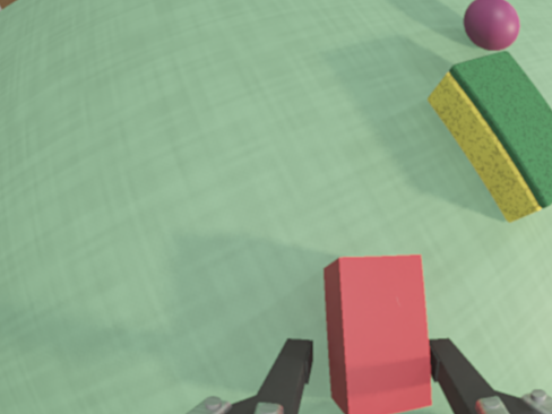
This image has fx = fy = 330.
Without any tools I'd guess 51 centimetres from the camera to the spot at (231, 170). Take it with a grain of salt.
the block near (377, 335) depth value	10 centimetres
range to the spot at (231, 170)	15.1 centimetres
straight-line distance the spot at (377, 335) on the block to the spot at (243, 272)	6.1 centimetres
